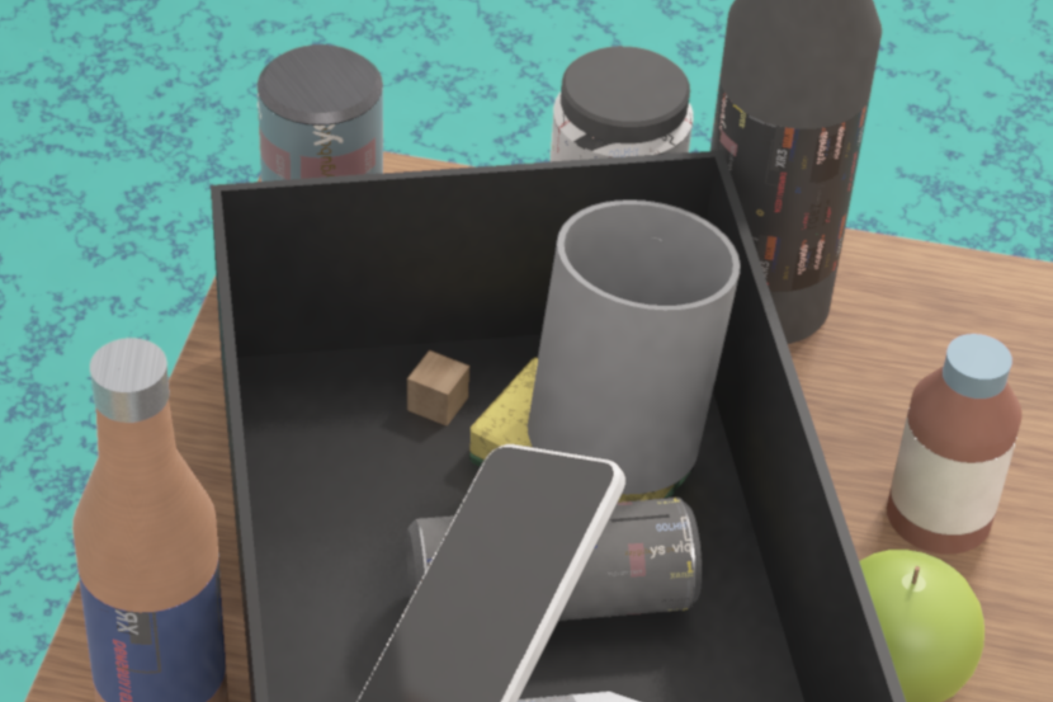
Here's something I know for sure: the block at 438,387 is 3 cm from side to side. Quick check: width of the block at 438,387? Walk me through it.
Physical span: about 3.0 cm (given)
There's nothing to calculate: the width is 3.0 cm.
